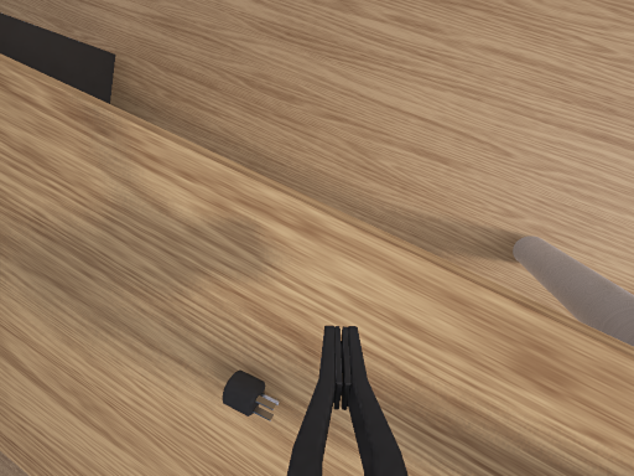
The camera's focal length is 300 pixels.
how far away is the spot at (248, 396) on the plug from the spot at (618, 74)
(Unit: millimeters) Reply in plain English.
About 1094 mm, straight-line.
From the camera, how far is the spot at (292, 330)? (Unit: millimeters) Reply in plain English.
Roughly 256 mm.
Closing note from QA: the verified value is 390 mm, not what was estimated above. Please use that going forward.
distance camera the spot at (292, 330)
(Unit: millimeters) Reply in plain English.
390 mm.
